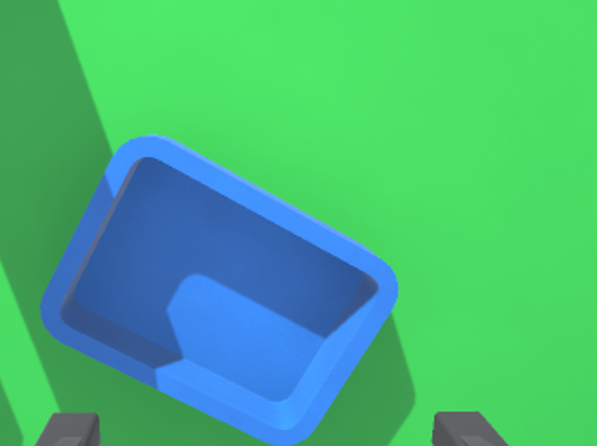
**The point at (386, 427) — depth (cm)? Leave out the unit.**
21.4

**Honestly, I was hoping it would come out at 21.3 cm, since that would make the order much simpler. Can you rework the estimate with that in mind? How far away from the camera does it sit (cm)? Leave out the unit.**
21.4

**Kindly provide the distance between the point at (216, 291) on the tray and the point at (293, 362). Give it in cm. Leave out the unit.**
3.9

